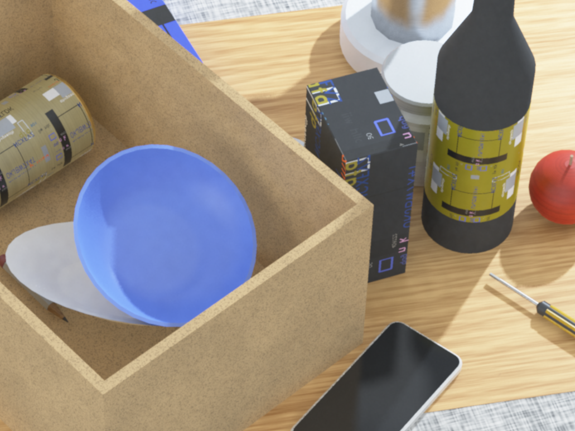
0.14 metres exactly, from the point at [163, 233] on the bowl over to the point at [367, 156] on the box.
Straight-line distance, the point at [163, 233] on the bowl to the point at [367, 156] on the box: 0.14 metres.
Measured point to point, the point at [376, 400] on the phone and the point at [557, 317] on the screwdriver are 0.14 metres apart.
